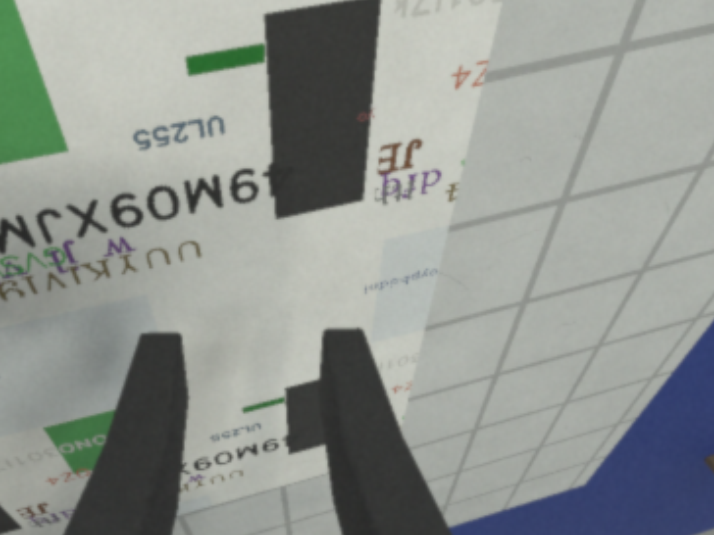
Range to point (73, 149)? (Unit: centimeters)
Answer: 10.7 centimetres
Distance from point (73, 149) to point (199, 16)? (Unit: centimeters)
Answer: 3.4 centimetres
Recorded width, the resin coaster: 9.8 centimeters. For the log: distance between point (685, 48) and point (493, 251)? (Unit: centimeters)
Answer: 6.4 centimetres
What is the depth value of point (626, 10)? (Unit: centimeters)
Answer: 13.4 centimetres
